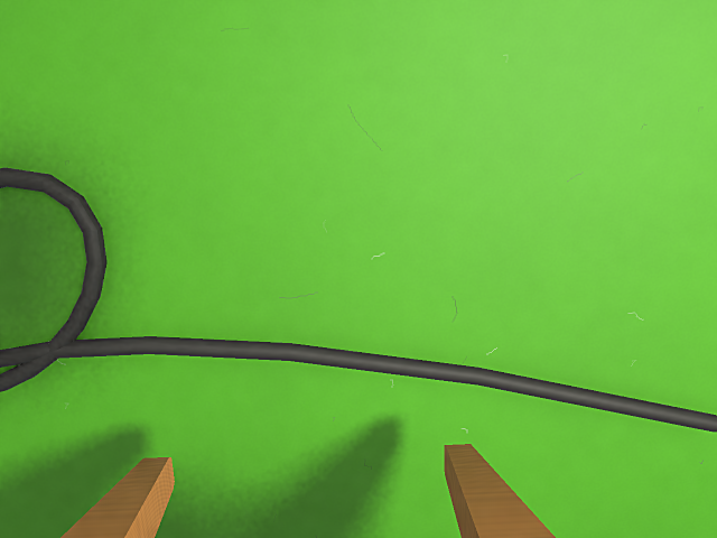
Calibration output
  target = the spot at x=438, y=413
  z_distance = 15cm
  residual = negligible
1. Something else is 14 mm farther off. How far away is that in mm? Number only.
164
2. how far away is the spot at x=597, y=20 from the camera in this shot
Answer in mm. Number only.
126
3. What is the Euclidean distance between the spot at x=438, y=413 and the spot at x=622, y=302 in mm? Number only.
53
